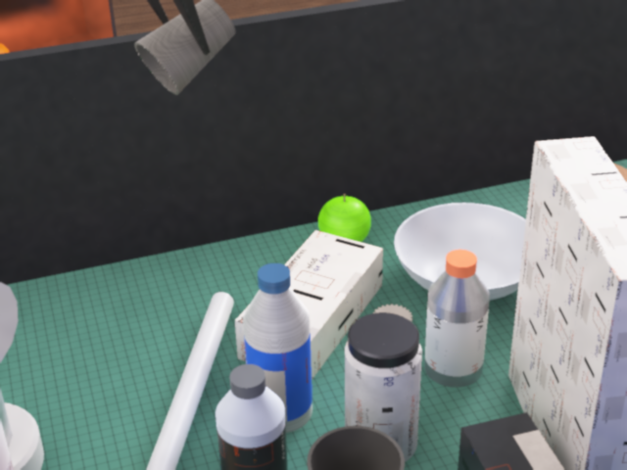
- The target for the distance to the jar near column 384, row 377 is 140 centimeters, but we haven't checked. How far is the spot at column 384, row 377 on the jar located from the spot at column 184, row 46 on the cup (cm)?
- about 42.7 cm
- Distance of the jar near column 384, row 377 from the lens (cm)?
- about 90.9 cm
